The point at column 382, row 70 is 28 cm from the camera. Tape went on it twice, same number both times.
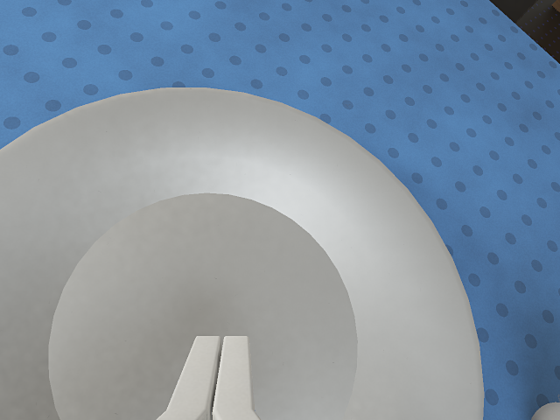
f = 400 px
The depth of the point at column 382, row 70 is 28 cm.
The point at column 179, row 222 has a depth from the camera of 19.3 cm.
